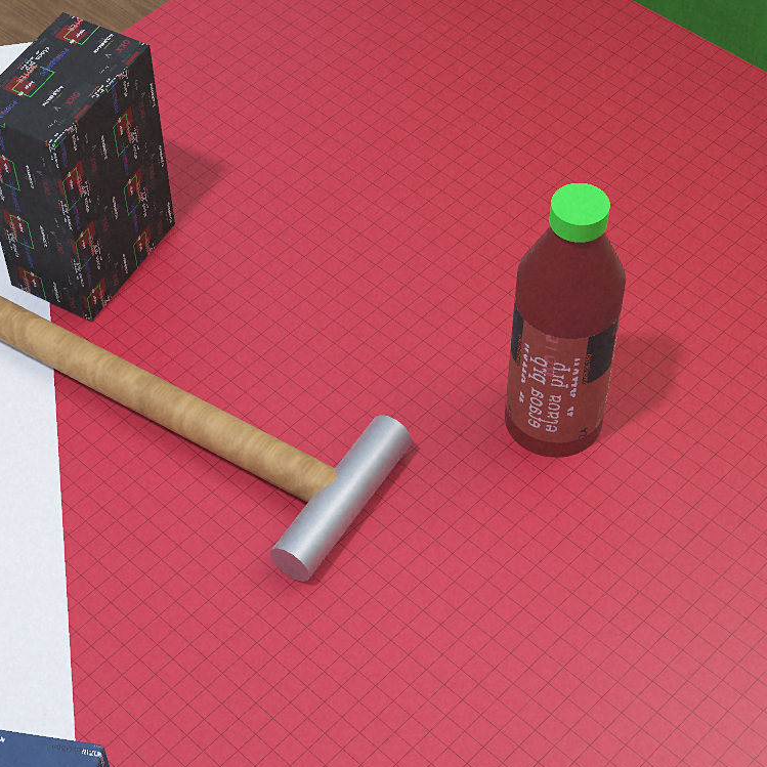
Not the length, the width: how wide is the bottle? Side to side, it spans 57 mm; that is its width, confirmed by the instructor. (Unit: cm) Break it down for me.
Real size ≈ 5.7 cm (as stated)
There's nothing to calculate: the width is 5.7 cm.
